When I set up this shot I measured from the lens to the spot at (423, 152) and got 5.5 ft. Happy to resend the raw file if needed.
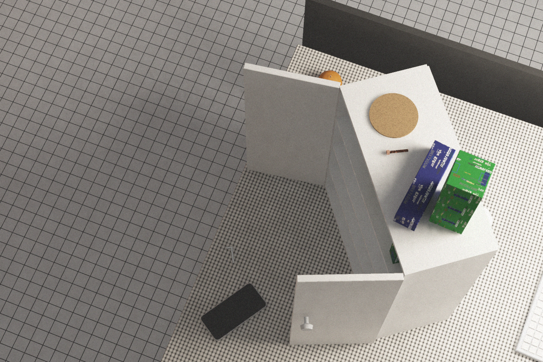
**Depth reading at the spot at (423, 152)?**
5.5 ft

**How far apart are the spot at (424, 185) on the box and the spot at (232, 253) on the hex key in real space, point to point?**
Approx. 2 ft

